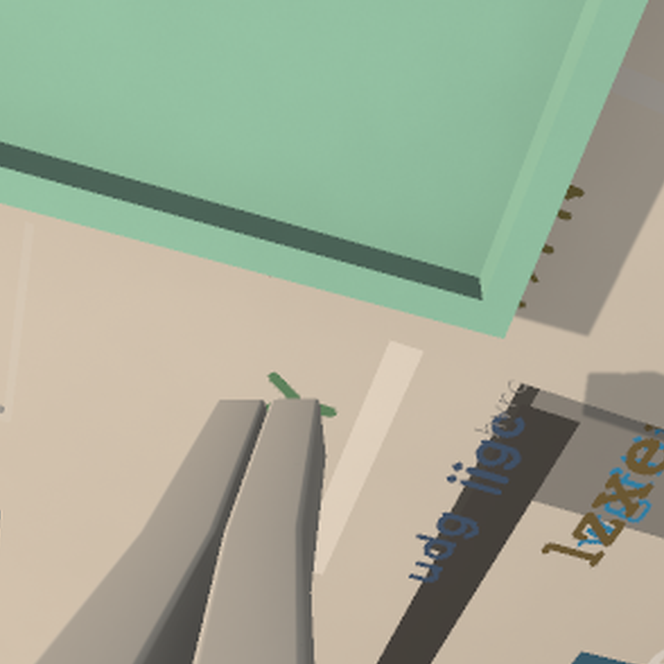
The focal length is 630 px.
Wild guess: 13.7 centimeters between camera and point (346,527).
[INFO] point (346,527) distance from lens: 19.6 centimeters
